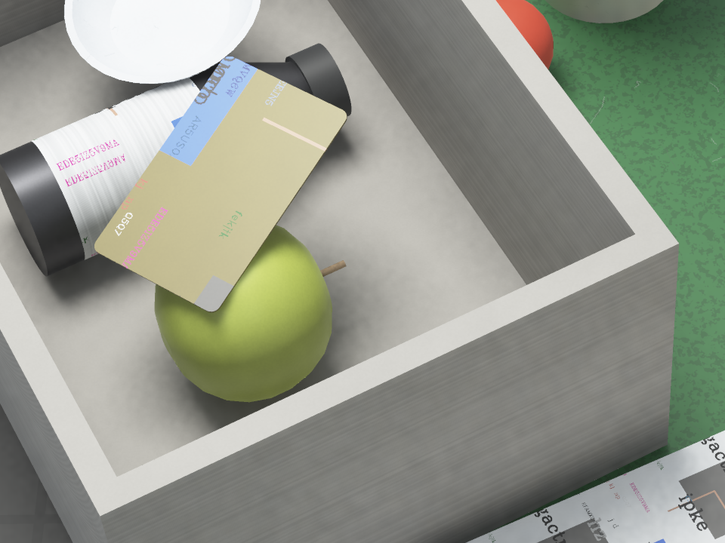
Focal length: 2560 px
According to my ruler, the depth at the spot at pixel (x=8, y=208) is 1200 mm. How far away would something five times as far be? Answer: 6000 mm.
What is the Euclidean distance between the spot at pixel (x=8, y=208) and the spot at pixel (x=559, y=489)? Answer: 296 mm.
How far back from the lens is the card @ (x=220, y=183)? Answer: 1102 mm.
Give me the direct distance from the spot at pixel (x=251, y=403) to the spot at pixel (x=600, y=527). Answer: 171 mm.
